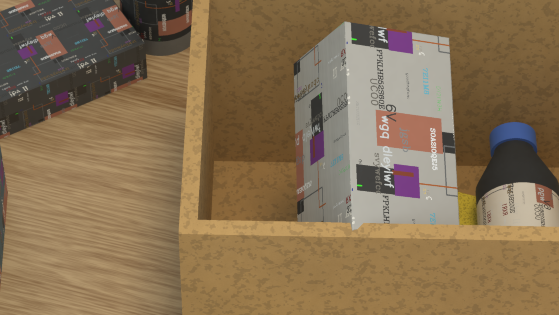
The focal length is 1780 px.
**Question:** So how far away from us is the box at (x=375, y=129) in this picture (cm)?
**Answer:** Roughly 98.7 centimetres.

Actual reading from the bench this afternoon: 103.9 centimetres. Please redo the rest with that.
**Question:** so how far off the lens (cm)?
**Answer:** The camera is 103.9 centimetres from the box at (x=375, y=129).

